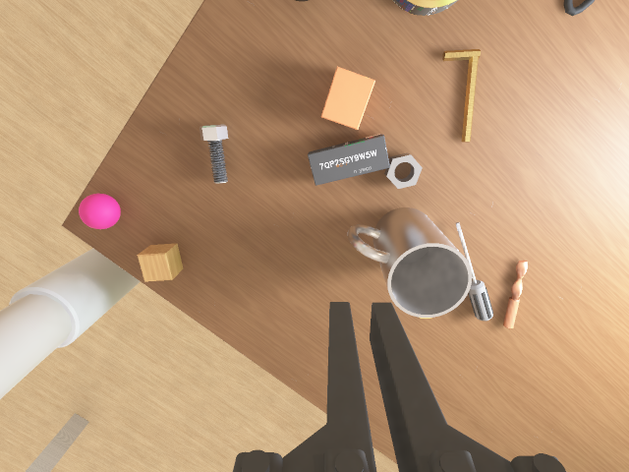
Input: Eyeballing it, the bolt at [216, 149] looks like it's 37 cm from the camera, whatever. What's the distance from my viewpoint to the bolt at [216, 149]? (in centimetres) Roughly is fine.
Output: ~36 cm
